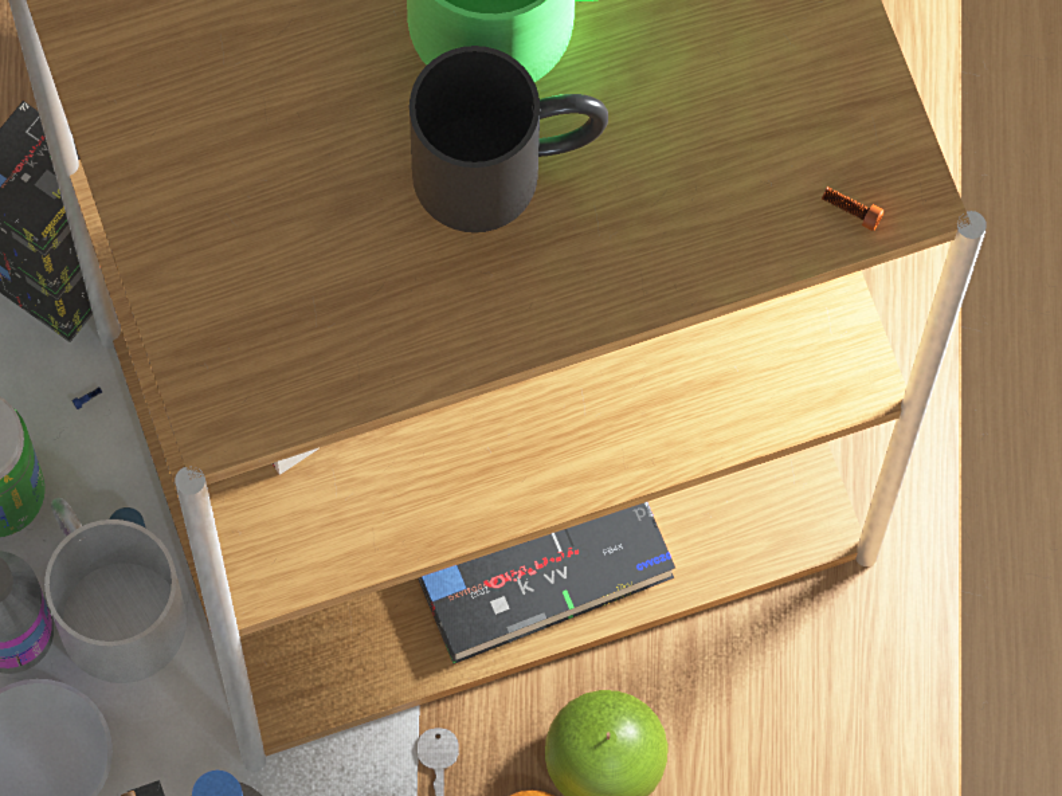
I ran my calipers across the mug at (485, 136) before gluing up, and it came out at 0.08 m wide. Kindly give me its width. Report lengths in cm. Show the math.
Real span = 8.0 cm (given)
There's nothing to calculate: the width is 8.0 cm.
